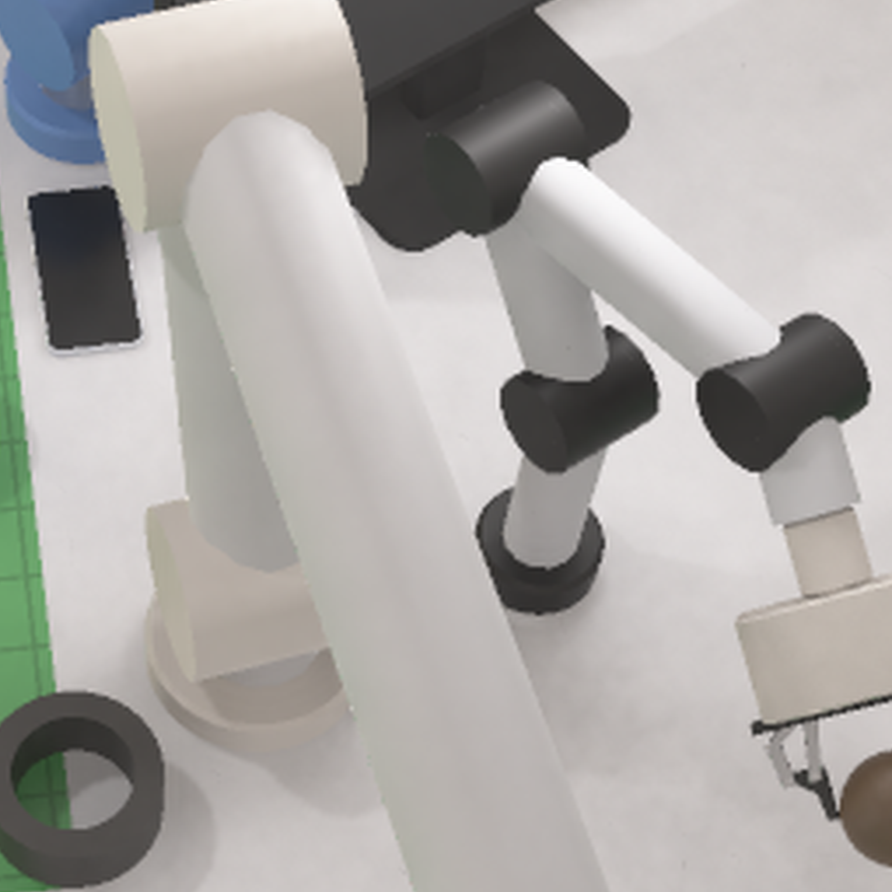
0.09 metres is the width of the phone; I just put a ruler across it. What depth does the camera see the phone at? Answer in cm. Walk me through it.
Actual size ~ 9.0 cm (as stated)
Opposite edges: (36, 278), (132, 263)
Apparent size = sqrt((132 - 36)**2 + (278 - 263)**2) = 97 px
Focal length ~ 2460 px
Depth = focal length * actual size / apparent size = 2460 * 9.0 / 97 = 228.2 cm
